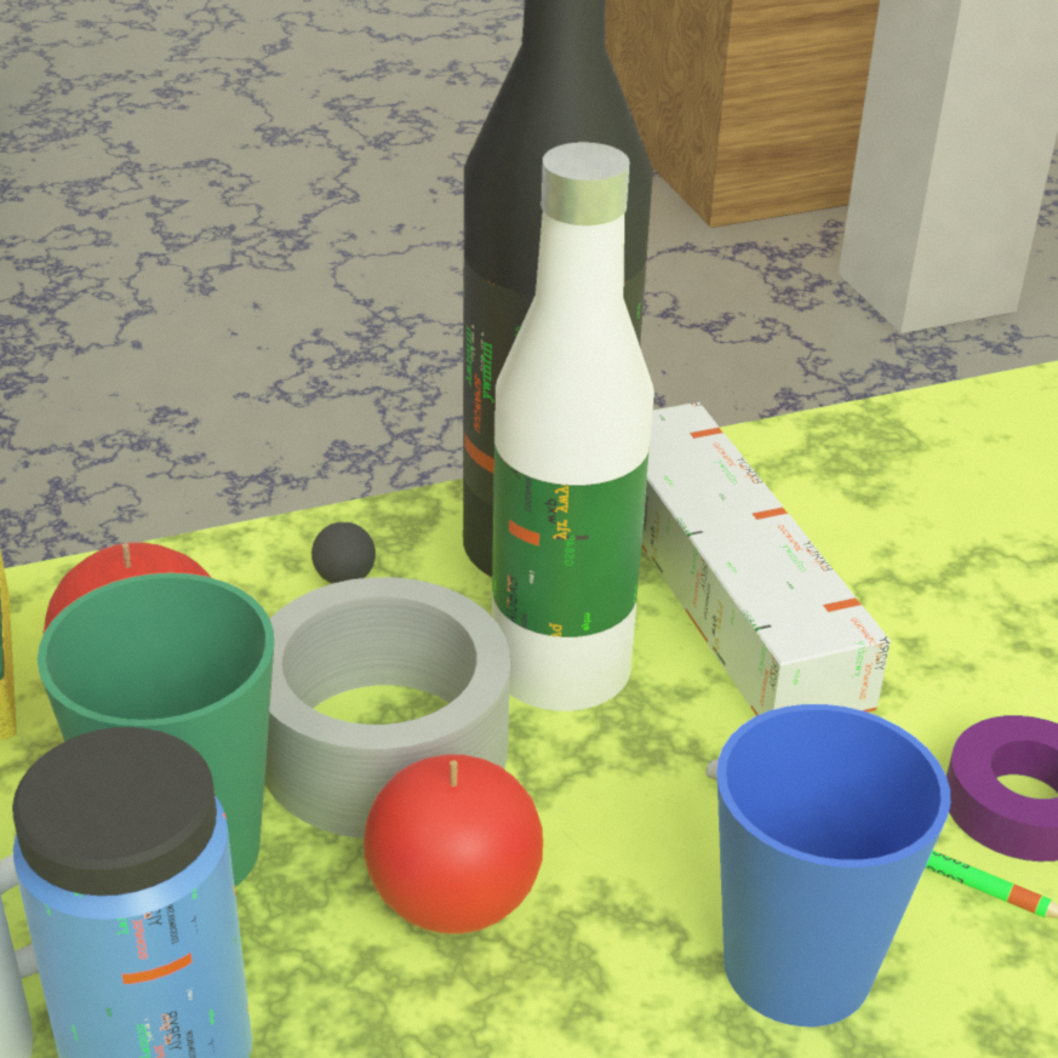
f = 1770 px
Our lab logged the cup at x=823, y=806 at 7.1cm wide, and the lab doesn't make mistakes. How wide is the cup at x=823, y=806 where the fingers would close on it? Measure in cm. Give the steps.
Real size = 7.1 cm, as given
Answer: 7.1 cm
